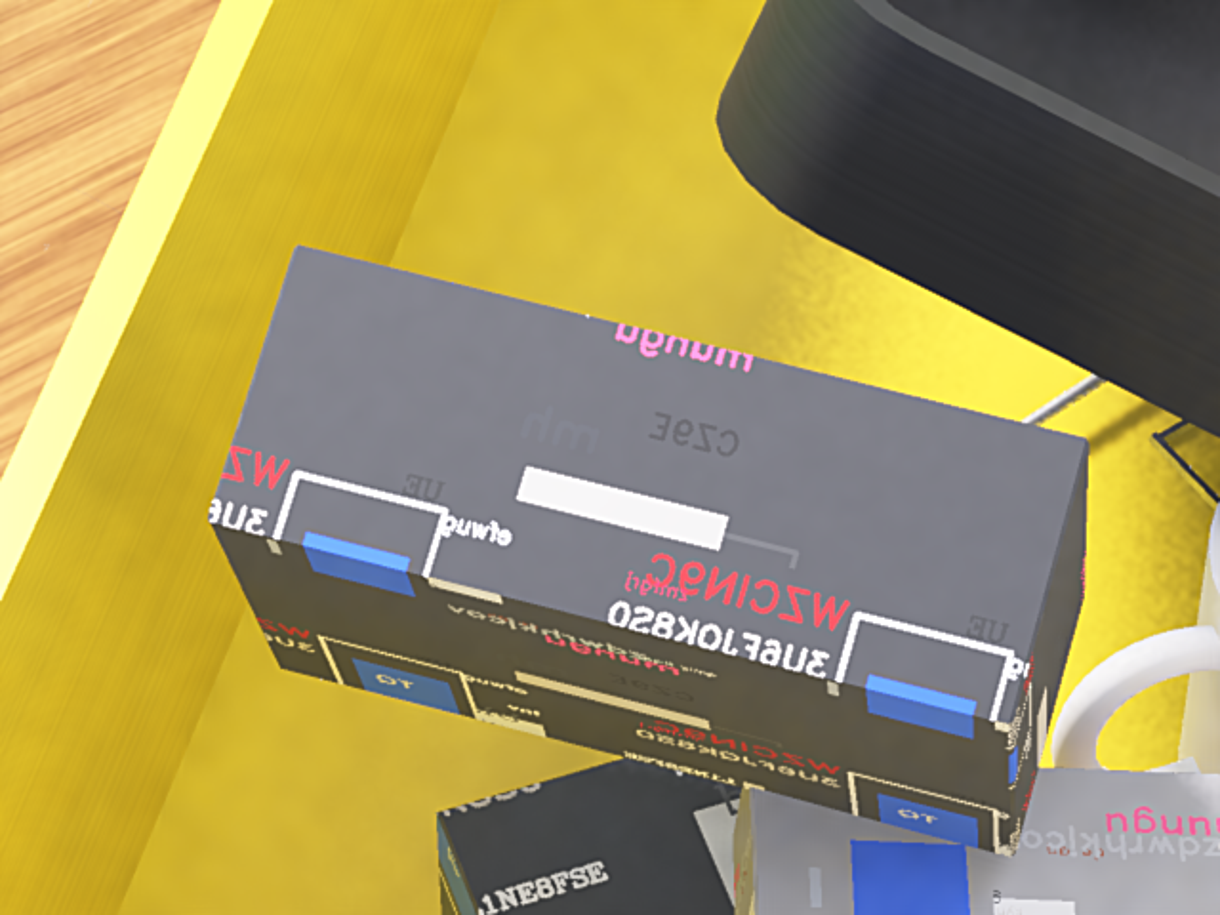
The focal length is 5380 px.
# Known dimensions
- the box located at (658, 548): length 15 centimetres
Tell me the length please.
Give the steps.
True span = 15.0 cm (from the question)
So the length is 15.0 cm.
